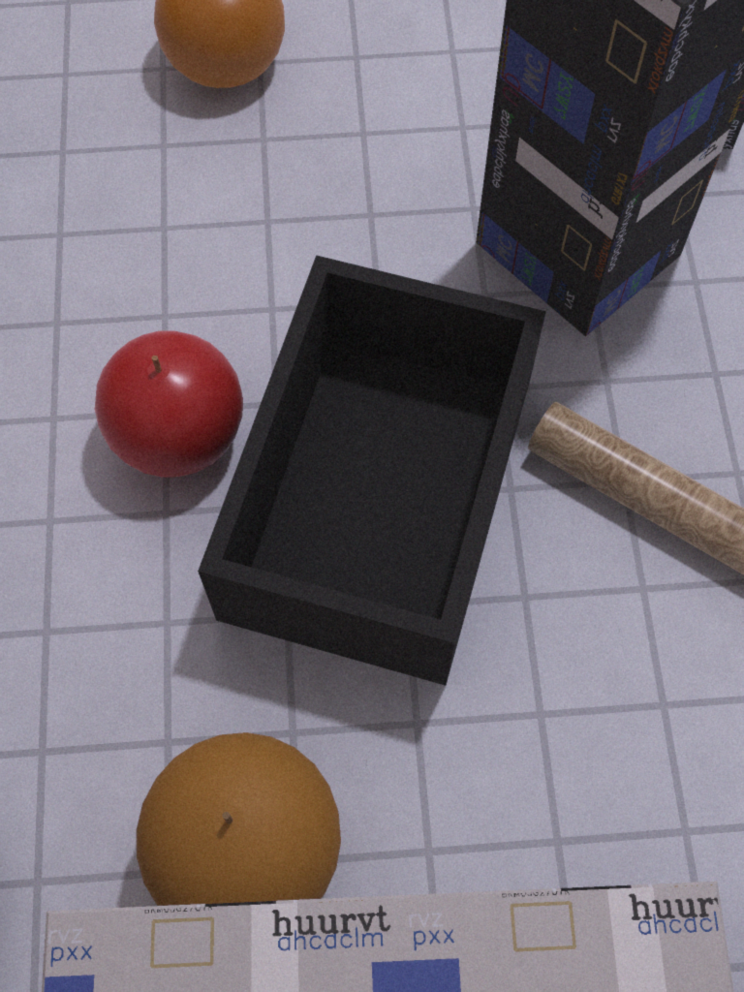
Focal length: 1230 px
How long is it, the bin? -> about 6.5 in
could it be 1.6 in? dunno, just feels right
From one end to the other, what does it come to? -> about 6.5 in
